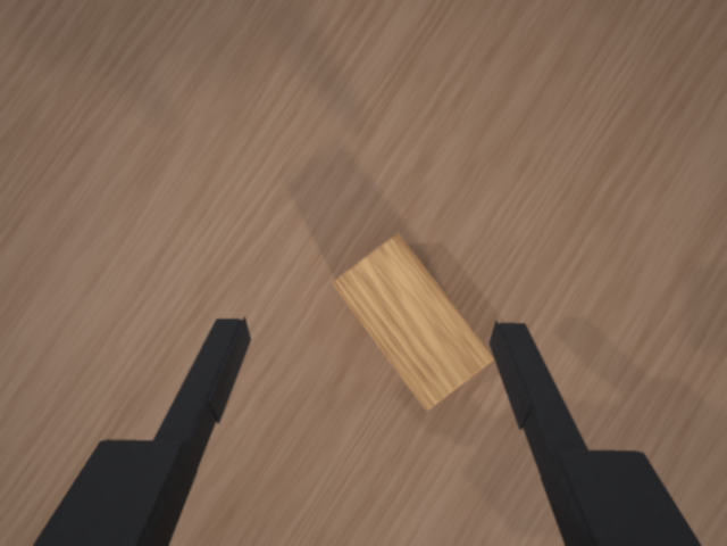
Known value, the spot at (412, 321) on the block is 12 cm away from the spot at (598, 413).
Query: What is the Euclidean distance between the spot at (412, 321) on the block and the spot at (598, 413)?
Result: The spot at (412, 321) on the block and the spot at (598, 413) are 12 cm apart.
